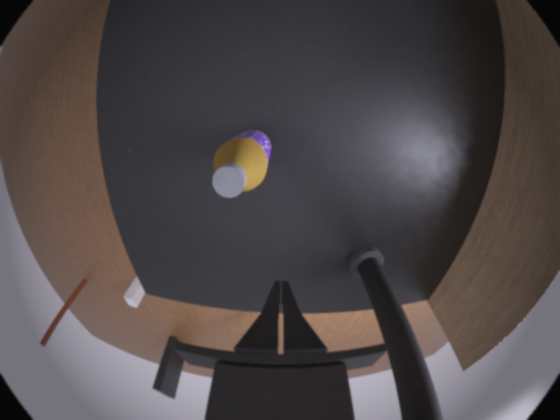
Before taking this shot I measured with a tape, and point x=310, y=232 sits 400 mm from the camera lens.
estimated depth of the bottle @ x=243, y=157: 184 mm
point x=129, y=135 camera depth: 298 mm
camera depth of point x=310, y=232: 400 mm
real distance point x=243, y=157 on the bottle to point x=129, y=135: 301 mm
